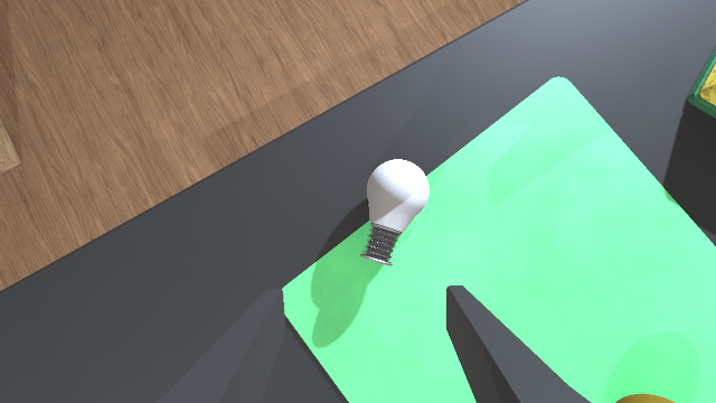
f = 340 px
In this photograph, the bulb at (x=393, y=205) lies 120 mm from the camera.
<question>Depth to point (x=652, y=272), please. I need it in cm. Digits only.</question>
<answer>13.8</answer>
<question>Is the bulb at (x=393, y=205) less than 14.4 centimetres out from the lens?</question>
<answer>Yes.</answer>
